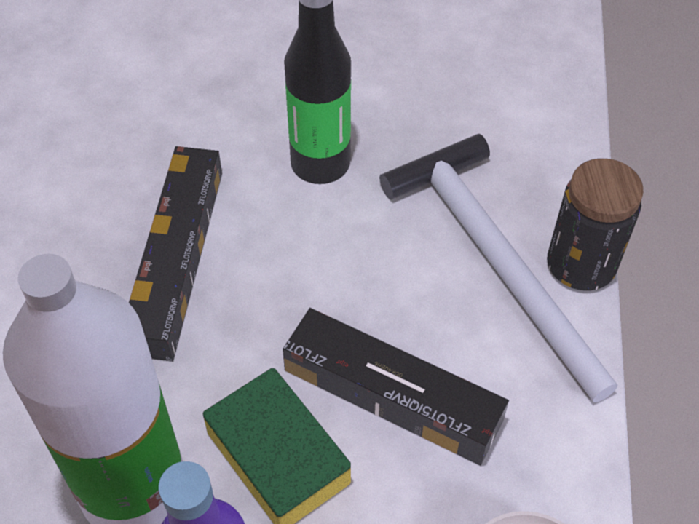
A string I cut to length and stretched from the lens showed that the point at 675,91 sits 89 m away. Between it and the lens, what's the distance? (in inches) 89 m can't be right. It looks like about 89.4 inches.
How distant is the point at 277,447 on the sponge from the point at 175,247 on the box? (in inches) About 8.6 inches.
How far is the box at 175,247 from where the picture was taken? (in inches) About 37.6 inches.
